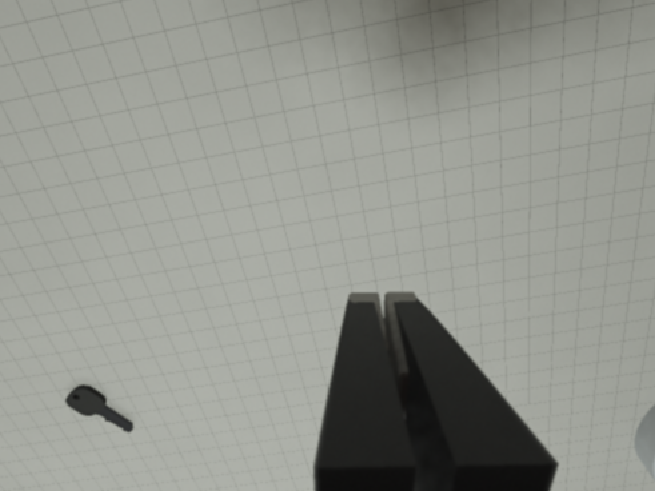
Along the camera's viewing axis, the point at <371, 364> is 6.7 centimeters out.
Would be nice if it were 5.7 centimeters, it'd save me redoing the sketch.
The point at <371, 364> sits 6.7 centimeters from the camera.
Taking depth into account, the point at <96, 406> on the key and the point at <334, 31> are 22.9 centimeters apart.
